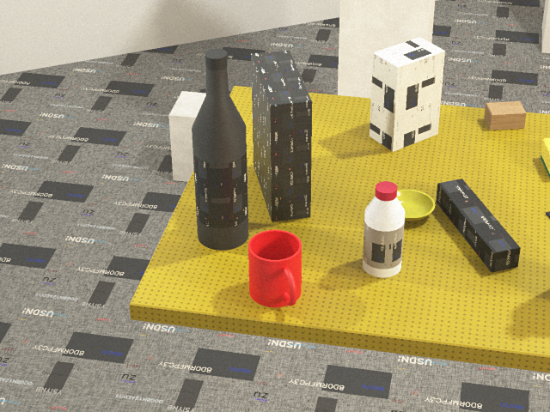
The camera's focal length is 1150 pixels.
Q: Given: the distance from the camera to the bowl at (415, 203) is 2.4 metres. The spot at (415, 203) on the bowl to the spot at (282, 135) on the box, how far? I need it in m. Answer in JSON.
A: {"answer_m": 0.34}
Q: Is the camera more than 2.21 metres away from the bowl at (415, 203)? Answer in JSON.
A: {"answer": true}
